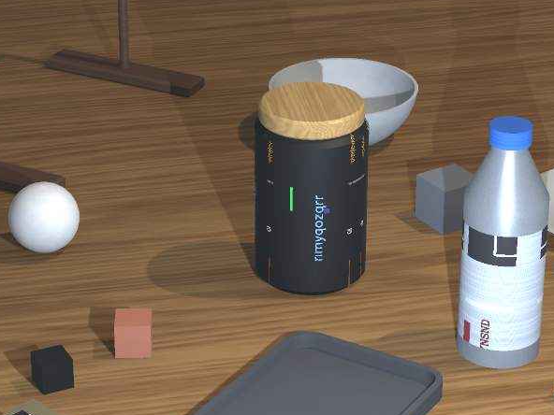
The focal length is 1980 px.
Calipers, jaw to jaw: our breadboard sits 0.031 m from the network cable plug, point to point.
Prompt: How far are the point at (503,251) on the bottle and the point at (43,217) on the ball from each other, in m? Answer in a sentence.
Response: The point at (503,251) on the bottle and the point at (43,217) on the ball are 0.4 m apart.

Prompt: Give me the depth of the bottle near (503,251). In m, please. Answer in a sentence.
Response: The bottle near (503,251) has a depth from the camera of 1.4 m.

